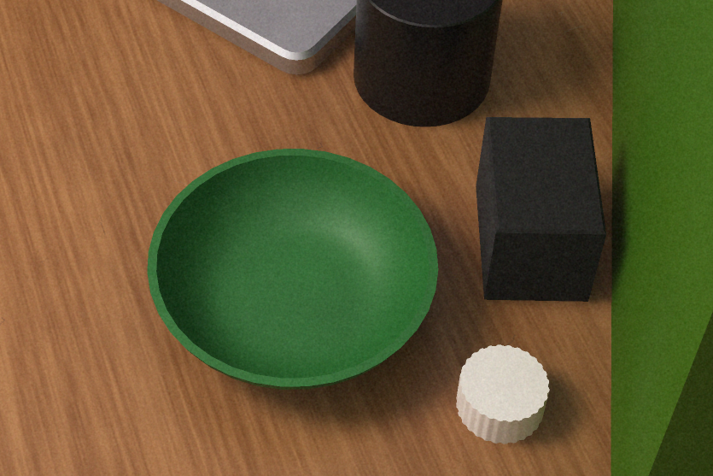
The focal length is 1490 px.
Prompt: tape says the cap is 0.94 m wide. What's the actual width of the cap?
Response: That 0.94 m doesn't fit this picture. I'd estimate 0.03 m.

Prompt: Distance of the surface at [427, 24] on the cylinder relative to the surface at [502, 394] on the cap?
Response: approximately 0.13 m

